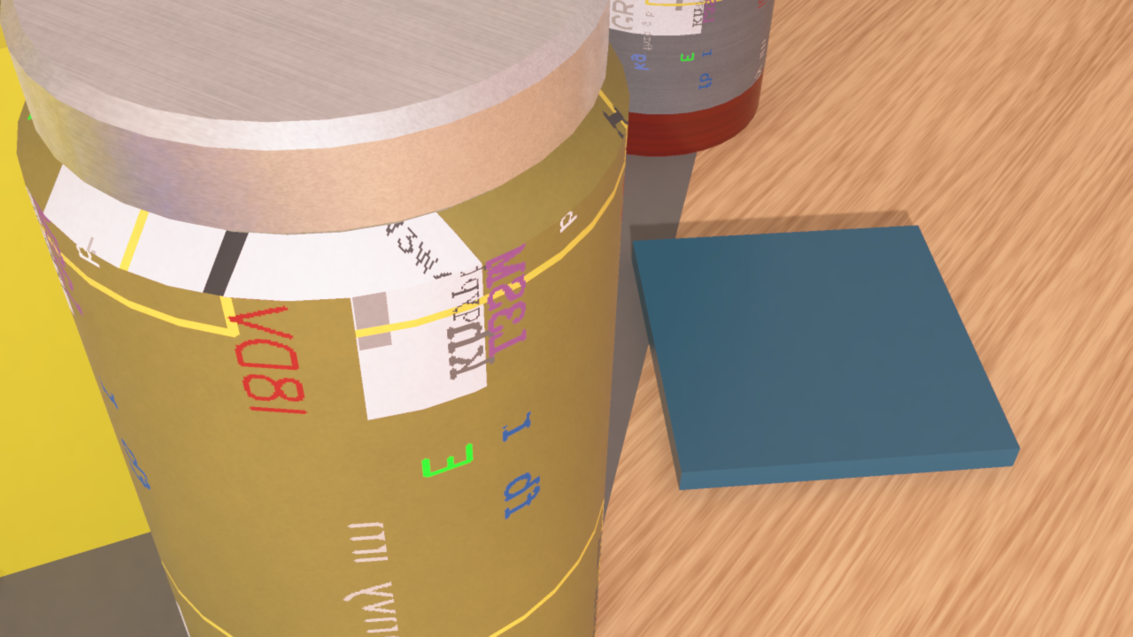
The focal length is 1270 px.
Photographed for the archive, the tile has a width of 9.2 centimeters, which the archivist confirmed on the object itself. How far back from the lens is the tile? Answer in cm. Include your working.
True span ≈ 9.2 cm (given)
Edge pixels: (653, 365), (971, 342)
Apparent span = √((971 - 653)² + (365 - 342)²) = 319 px
Distance = focal length · true span / apparent span = 1270 · 9.2 / 319 = 36.6 cm
